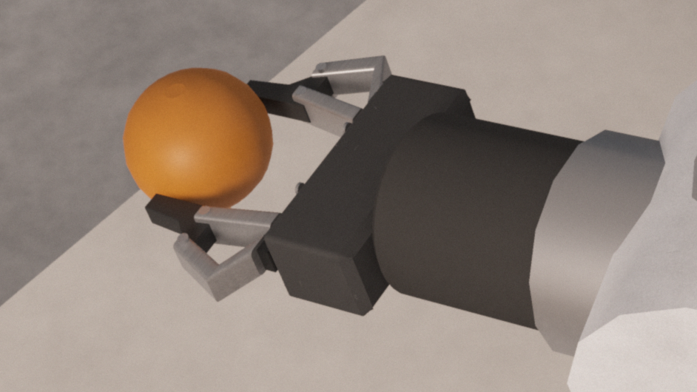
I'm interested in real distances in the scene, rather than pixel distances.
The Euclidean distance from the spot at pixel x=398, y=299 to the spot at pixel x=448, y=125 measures 40 cm.
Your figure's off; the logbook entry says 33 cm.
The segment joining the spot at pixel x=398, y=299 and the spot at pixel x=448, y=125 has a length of 33 cm.
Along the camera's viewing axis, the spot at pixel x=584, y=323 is 62 cm out.
